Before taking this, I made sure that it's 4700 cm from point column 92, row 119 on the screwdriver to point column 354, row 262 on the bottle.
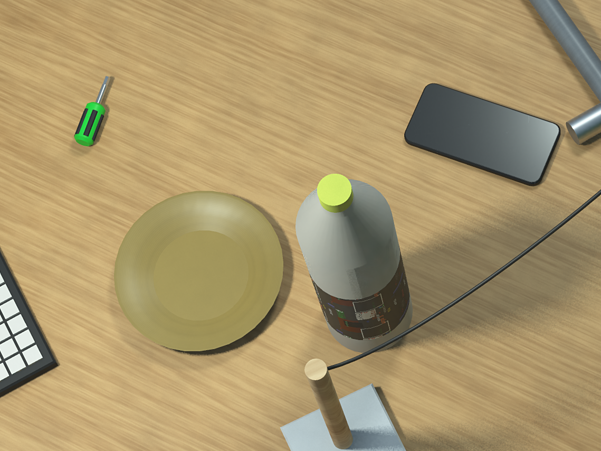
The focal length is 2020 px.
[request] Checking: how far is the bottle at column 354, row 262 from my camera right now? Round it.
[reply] approx. 179 cm
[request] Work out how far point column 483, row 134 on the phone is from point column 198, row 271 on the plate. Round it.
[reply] approx. 32 cm
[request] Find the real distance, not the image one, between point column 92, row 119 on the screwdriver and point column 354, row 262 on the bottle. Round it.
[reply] That 4700 cm doesn't fit this picture. I'd estimate 45 cm.
